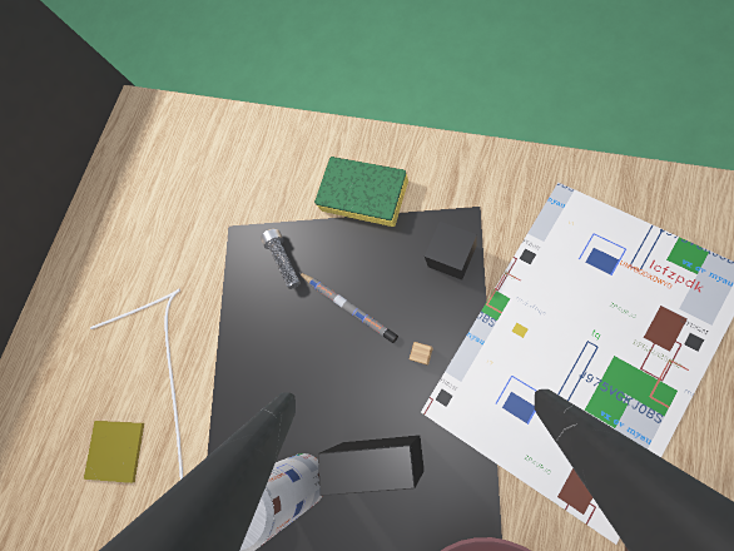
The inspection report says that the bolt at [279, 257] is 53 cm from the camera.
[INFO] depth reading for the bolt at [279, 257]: 53 cm
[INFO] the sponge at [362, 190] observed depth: 52 cm
